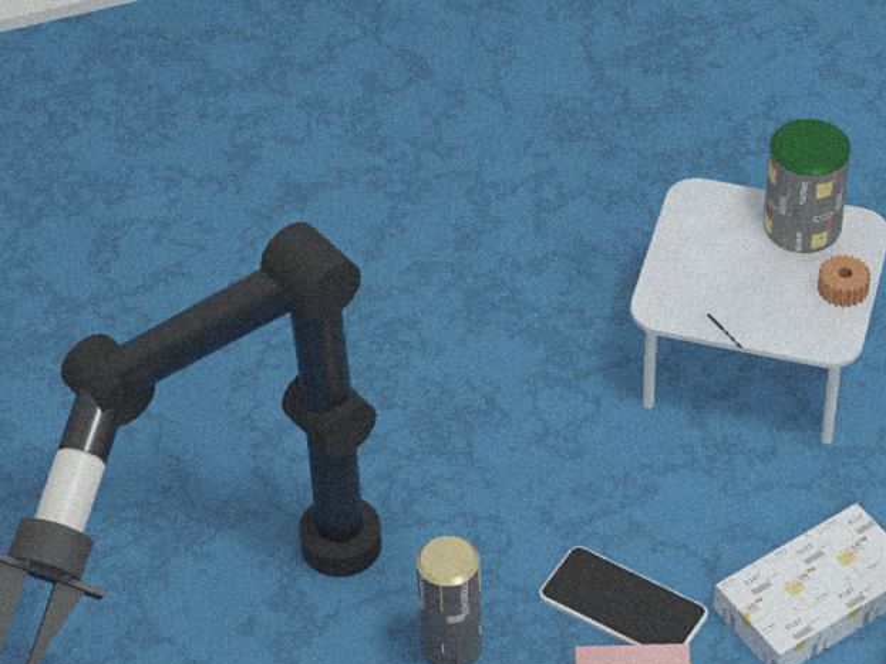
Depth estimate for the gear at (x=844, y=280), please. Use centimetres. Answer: 249 cm
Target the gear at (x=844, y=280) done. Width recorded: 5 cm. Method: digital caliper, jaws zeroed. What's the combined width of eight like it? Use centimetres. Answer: 40 cm
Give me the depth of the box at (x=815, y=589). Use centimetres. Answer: 257 cm
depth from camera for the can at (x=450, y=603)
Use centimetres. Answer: 246 cm
